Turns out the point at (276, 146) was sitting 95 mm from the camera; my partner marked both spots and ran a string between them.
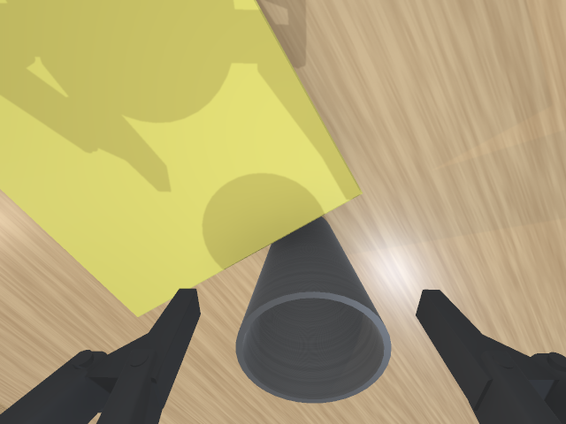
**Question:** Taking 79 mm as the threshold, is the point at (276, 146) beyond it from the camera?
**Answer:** yes

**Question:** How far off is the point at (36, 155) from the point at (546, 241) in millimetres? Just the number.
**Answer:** 269

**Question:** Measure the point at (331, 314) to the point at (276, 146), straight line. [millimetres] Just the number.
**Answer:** 84

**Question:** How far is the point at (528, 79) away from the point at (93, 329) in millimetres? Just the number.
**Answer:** 323

